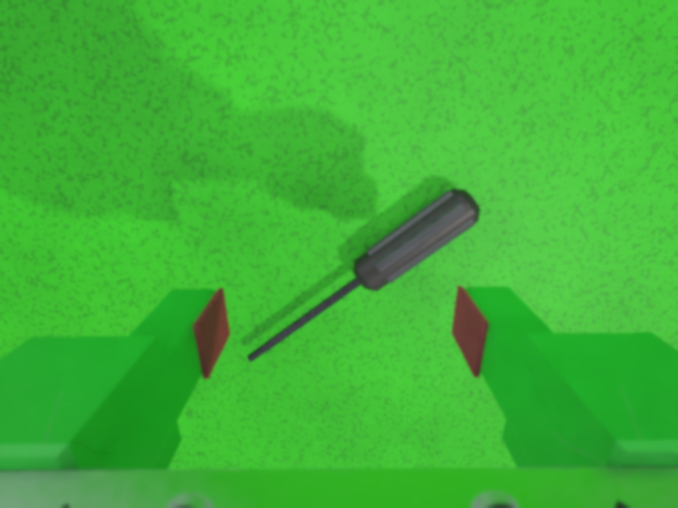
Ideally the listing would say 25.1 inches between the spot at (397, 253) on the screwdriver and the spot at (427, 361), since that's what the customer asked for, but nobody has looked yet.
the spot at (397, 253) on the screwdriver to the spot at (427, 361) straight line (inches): 2.7
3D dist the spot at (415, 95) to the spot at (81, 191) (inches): 5.4
